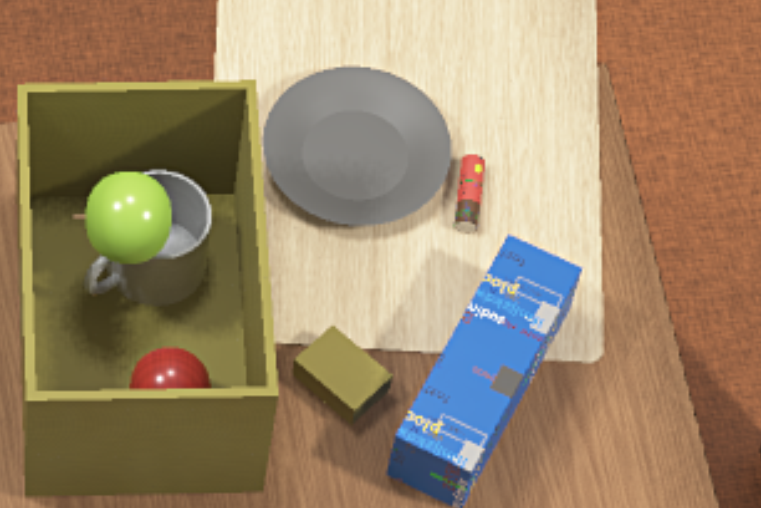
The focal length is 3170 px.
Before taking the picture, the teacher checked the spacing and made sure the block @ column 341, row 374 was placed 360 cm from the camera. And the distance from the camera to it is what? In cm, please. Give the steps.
Depth = 360.0 cm (as stated)
So the depth is 360.0 cm.
